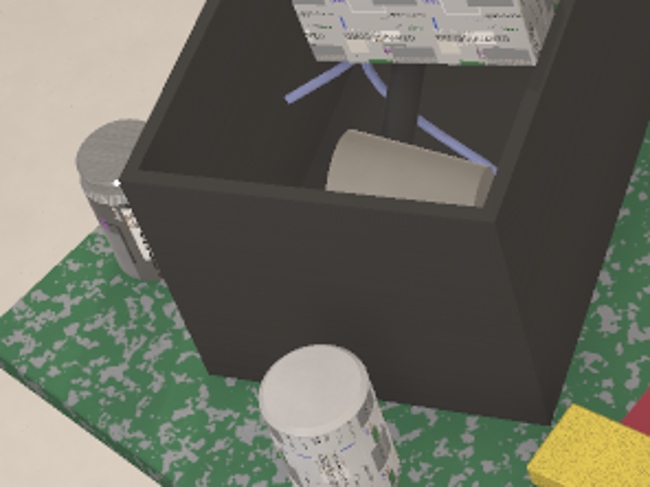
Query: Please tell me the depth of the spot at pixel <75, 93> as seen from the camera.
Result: 299cm
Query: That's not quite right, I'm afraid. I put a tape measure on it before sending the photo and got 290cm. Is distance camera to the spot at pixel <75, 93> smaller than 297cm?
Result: Yes
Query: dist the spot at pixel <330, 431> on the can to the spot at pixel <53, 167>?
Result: 155cm
